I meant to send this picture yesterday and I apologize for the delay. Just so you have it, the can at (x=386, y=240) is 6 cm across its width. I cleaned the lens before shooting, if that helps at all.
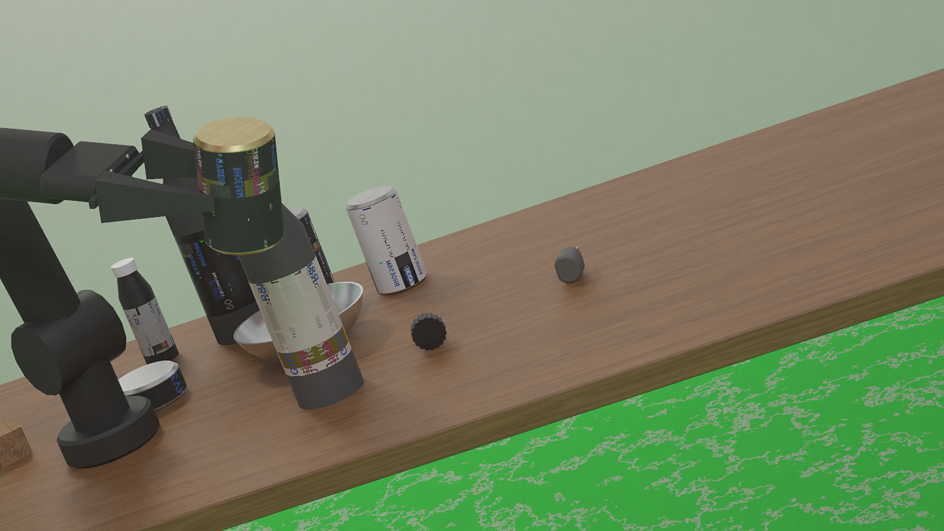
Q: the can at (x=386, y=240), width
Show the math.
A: Physical size = 6.0 cm, as given
There's nothing to calculate: the width is 6.0 cm.
